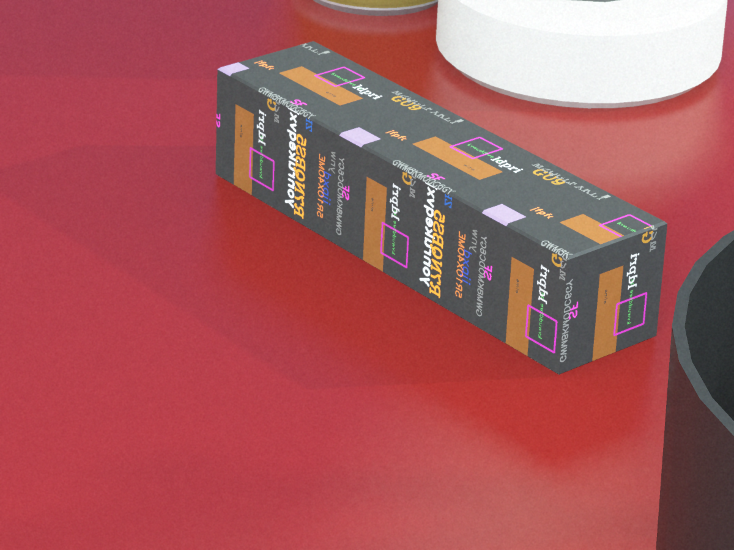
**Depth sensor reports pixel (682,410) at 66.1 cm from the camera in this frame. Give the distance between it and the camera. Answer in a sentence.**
The z-distance from the camera to pixel (682,410) is 66.1 cm.

